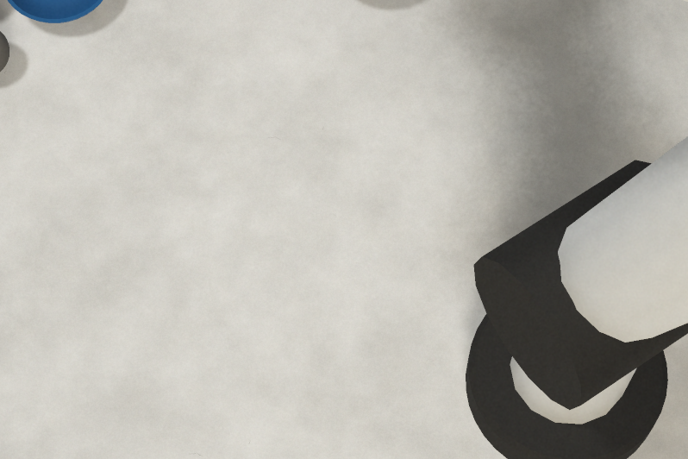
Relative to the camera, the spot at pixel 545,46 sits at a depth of 1113 mm.
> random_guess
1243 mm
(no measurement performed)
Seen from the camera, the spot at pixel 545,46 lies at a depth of 1113 mm.
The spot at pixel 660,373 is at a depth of 970 mm.
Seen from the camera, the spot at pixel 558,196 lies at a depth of 1062 mm.
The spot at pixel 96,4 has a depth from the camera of 1105 mm.
